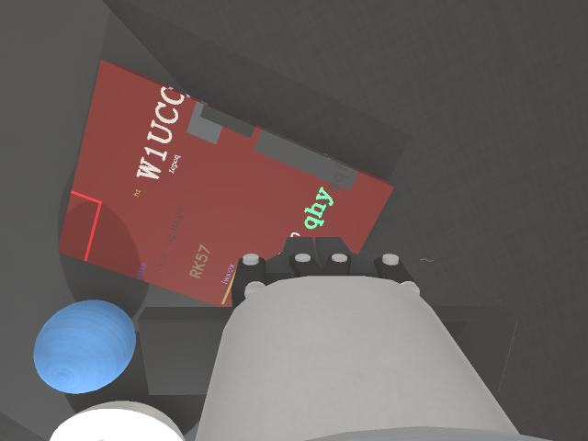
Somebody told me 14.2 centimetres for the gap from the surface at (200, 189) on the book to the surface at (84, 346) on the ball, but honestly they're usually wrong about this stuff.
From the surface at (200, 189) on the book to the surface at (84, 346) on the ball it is 11.3 centimetres.
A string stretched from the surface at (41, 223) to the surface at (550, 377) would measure 40 centimetres.
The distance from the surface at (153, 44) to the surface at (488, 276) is 26.4 centimetres.
